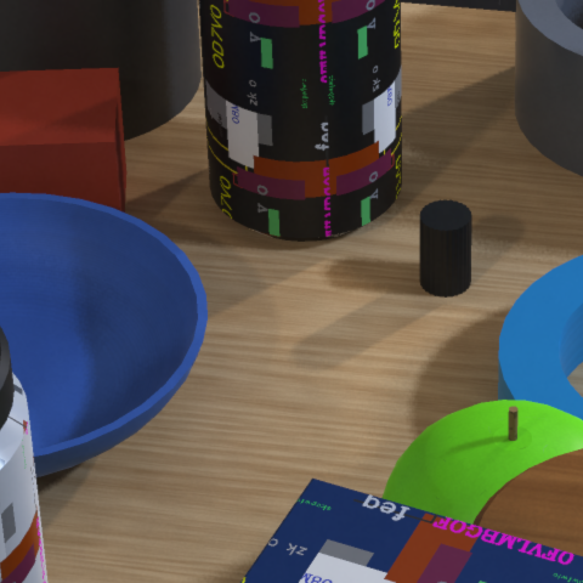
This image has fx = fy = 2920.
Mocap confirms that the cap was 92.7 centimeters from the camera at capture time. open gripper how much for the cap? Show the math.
Distance from the camera = 92.7 cm (given)
Opposite edges: (420, 248), (470, 248)
Size in the image = 470 - 420 = 50 px
True size = distance from the camera * size in the image / focal length = 92.7 * 50 / 2920 = 1.6 cm
